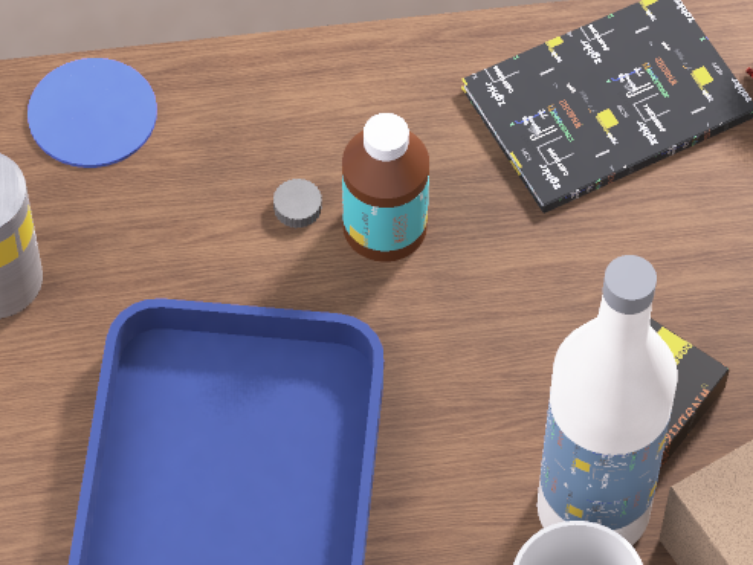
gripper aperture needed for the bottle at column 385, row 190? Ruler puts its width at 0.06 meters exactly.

0.06 meters

